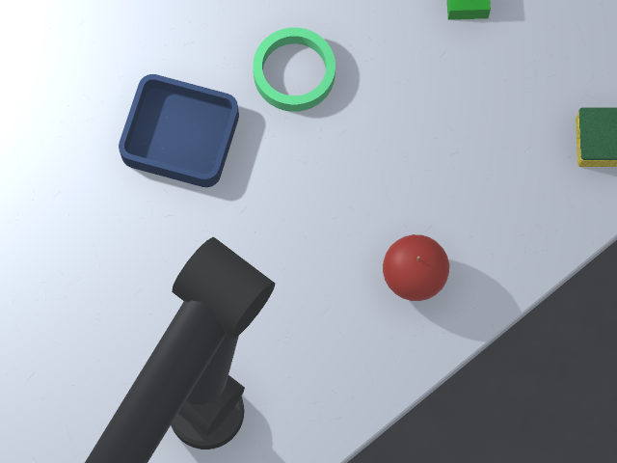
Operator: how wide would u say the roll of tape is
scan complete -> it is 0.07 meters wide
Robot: 0.07 meters.
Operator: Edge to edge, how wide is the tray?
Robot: Approximately 0.09 meters.
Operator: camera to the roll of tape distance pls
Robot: Approximately 1.47 meters.
